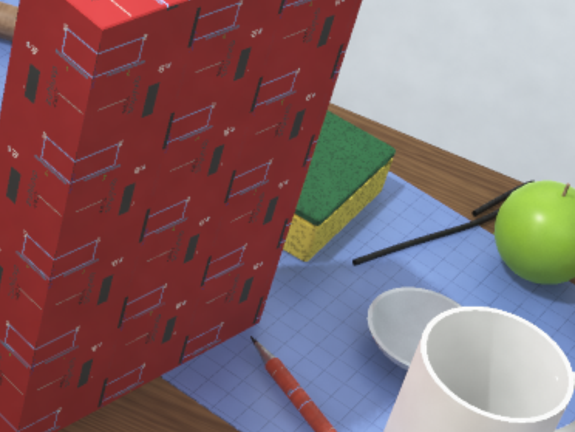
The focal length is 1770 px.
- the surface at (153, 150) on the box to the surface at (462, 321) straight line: 241 millimeters
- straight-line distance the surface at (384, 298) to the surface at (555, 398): 150 millimeters
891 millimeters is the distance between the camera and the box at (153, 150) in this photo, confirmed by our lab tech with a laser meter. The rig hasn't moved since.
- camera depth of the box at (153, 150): 891 millimeters
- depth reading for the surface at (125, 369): 1012 millimeters
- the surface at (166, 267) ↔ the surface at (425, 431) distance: 173 millimeters
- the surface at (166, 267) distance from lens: 974 millimeters
